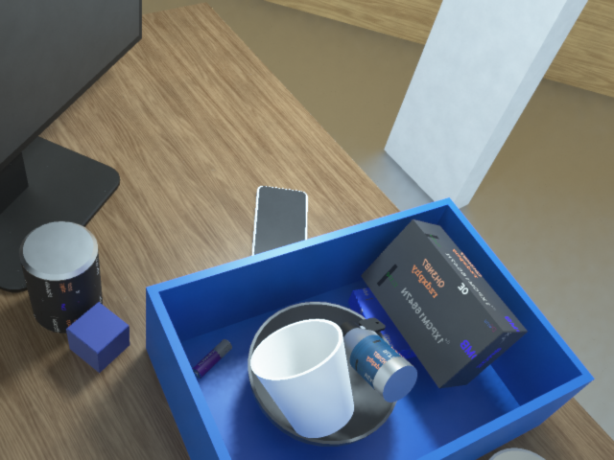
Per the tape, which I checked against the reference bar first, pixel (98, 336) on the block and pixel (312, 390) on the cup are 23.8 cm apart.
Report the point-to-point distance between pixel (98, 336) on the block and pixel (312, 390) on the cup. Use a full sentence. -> Measured in 3D, the distance from pixel (98, 336) on the block to pixel (312, 390) on the cup is 23.8 cm.
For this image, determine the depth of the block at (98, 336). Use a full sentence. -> Measured from the camera, the block at (98, 336) is 65.5 cm away.
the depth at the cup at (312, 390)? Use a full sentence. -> The cup at (312, 390) has a depth from the camera of 56.9 cm.
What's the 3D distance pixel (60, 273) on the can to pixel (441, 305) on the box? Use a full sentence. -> Measured point to point, pixel (60, 273) on the can and pixel (441, 305) on the box are 39.2 cm apart.
